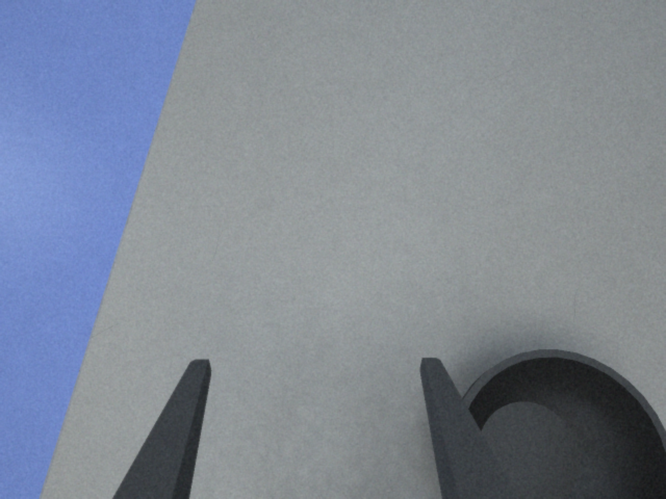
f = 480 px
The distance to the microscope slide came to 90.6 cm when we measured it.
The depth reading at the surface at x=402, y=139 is 24.9 cm.
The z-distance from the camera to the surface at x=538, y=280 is 22.9 cm.
